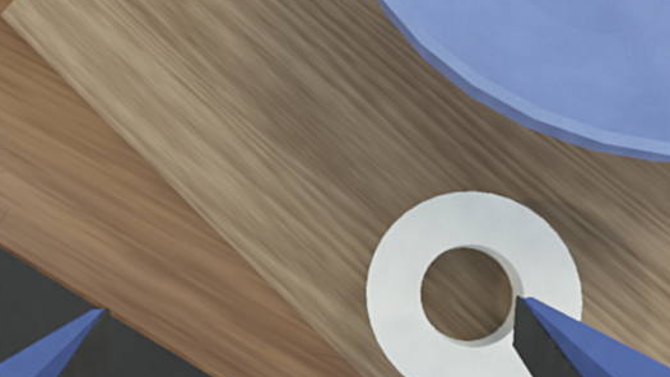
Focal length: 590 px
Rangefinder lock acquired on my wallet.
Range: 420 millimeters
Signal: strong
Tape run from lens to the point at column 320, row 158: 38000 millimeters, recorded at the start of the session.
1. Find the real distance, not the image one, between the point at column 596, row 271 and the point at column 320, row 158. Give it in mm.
103 millimeters
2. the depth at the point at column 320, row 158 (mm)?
38000 millimeters can't be right. It looks like about 217 millimeters.
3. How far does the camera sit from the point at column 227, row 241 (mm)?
216 millimeters
